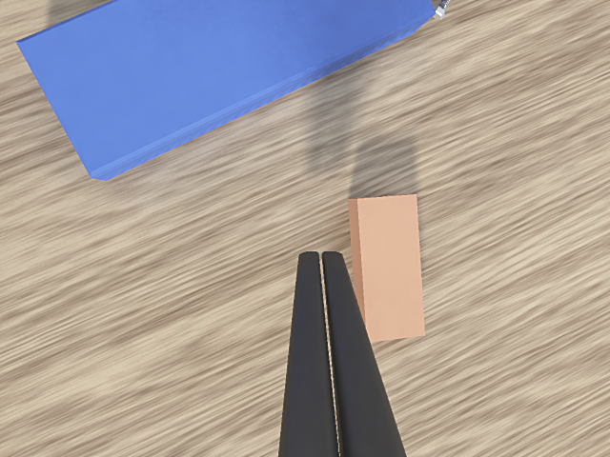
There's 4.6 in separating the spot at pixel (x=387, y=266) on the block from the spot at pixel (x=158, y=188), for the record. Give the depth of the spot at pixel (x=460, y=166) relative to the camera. Roughly 10.7 in
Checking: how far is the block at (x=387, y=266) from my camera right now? Roughly 9.8 in
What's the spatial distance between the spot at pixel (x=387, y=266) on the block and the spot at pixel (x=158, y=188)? 4.6 in
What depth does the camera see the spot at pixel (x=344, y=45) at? Roughly 8.8 in
